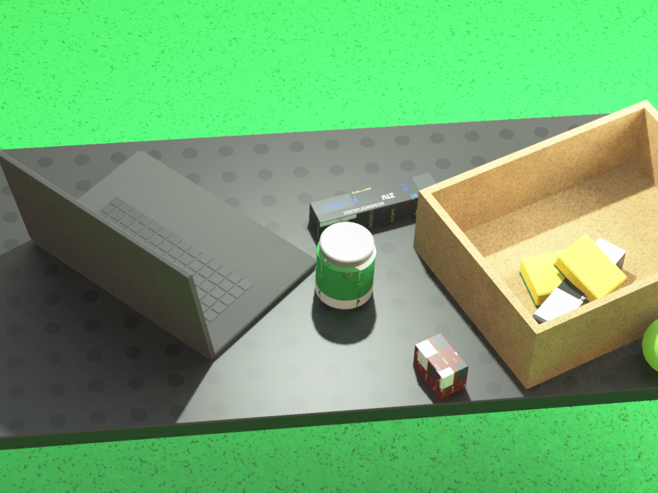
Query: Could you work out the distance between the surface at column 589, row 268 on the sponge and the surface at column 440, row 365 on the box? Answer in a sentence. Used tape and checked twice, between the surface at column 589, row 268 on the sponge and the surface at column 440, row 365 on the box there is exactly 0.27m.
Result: I get 0.27m.
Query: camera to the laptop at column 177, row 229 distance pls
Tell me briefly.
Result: 3.02m from the camera.
